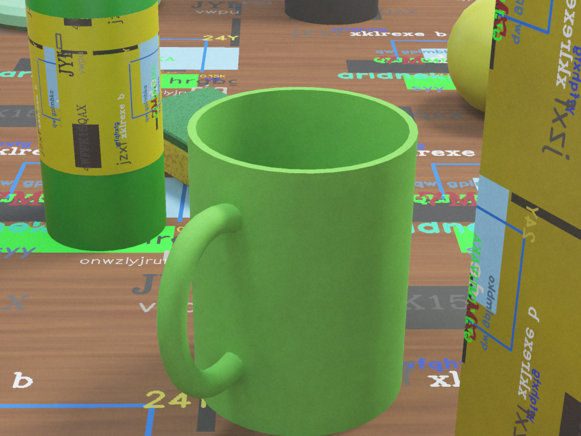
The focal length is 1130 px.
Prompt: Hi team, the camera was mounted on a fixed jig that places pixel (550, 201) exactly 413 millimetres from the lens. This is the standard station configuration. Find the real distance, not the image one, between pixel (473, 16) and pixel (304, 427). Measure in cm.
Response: 44.7cm

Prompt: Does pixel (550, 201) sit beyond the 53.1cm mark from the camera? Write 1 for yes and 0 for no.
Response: 0

